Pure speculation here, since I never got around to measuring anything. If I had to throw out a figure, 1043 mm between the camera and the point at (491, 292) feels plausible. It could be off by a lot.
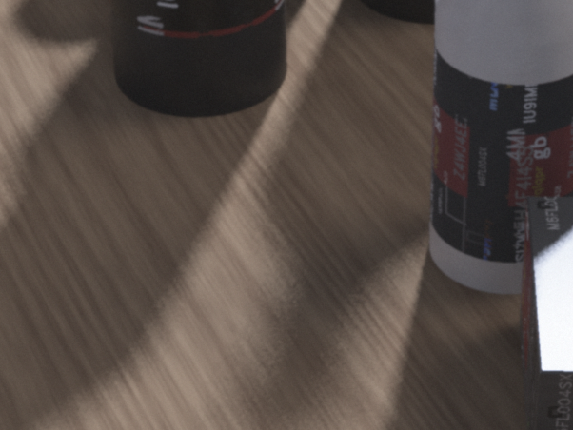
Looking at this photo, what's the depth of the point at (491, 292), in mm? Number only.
800

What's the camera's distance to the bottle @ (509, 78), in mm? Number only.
741

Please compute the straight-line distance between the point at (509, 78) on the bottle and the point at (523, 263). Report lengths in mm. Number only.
69

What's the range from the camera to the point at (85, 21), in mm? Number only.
963

